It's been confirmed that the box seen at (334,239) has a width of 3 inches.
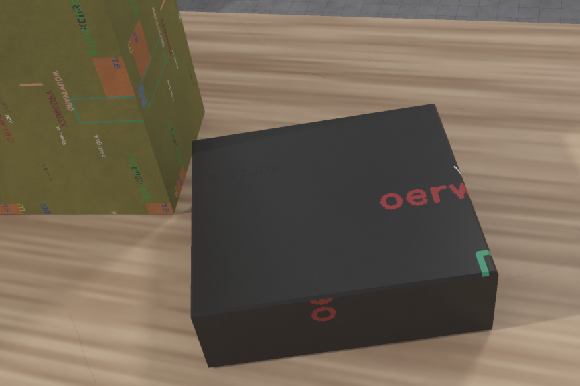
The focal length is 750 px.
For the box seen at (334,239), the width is 3 inches.
